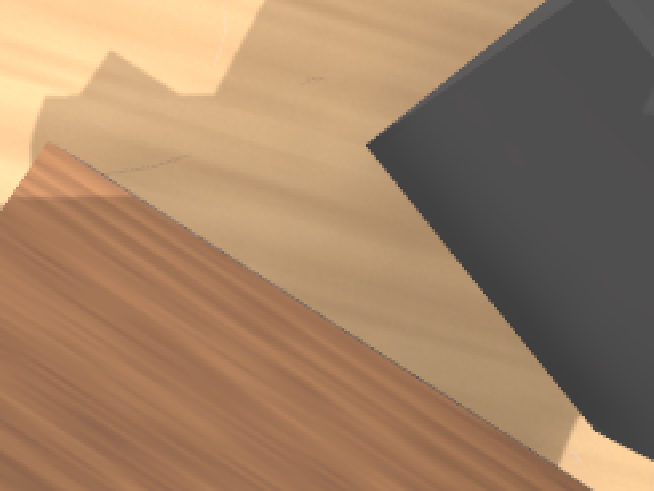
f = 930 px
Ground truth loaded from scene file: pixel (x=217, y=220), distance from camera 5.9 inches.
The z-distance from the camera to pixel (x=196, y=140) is 5.9 inches.
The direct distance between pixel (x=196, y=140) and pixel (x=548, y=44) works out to 3.5 inches.
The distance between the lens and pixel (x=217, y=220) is 5.9 inches.
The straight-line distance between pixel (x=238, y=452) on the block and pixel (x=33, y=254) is 1.4 inches.
